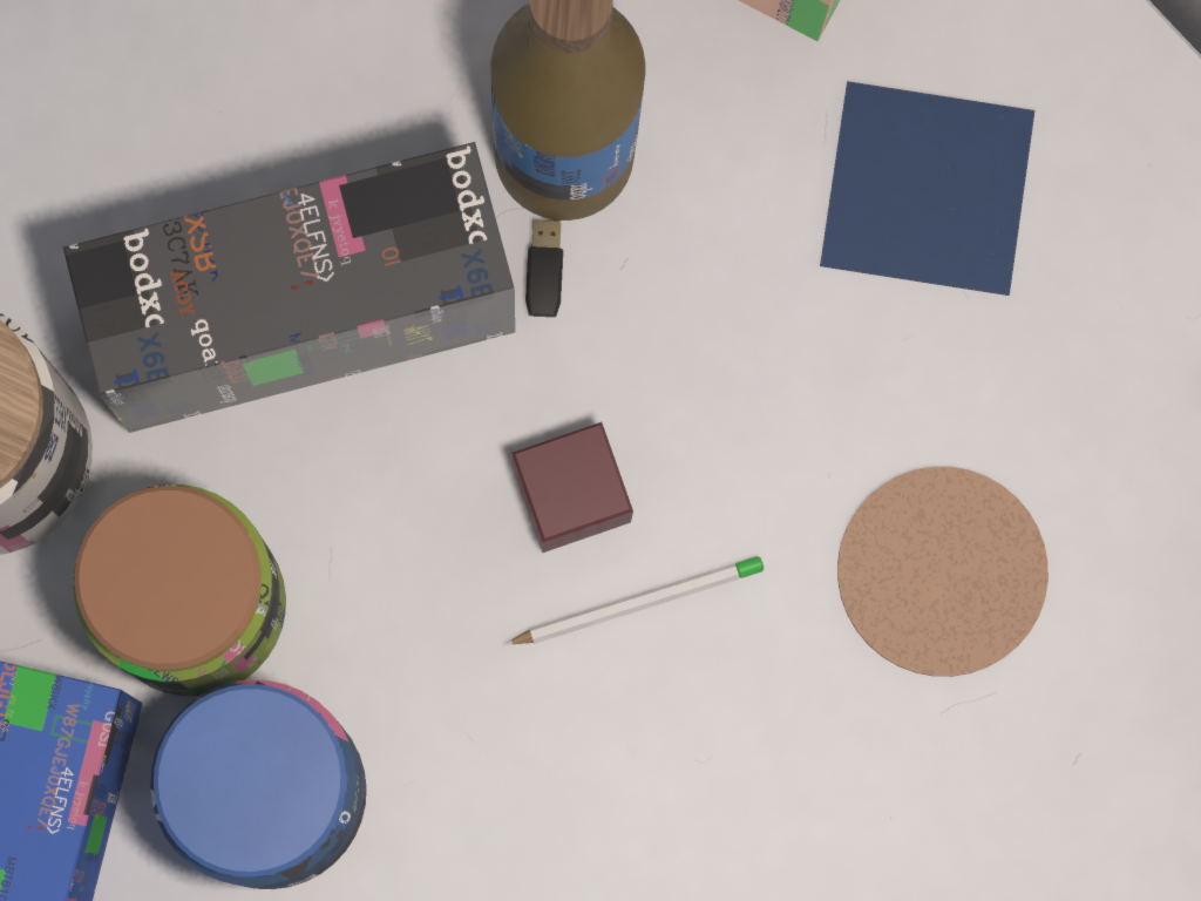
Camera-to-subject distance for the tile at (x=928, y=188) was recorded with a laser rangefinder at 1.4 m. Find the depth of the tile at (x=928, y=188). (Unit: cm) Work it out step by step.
Distance from the camera ≈ 140.0 cm (from the question)
So the depth is 140.0 cm.
